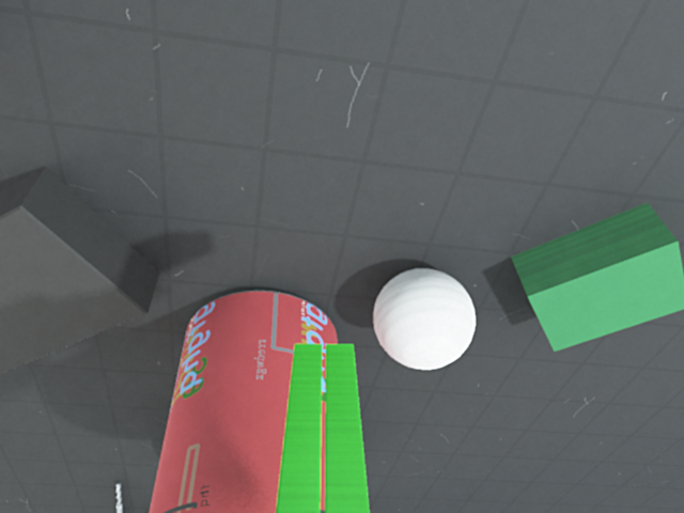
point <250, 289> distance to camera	24 cm
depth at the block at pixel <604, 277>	21.2 cm
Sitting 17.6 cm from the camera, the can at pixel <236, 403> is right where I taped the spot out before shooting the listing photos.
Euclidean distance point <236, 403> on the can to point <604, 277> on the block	13.8 cm
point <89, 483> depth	33.5 cm
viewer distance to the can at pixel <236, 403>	17.6 cm
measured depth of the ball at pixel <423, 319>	18.8 cm
